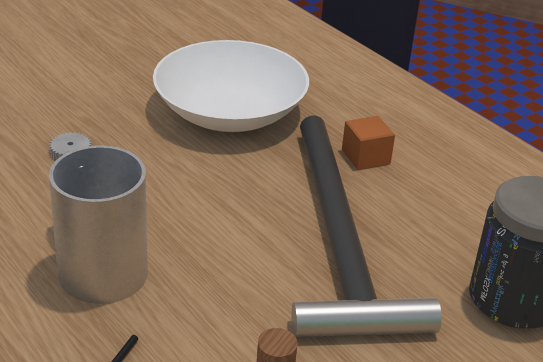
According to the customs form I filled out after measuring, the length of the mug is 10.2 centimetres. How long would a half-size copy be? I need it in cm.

5.1 centimetres

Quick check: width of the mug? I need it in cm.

5.8 centimetres

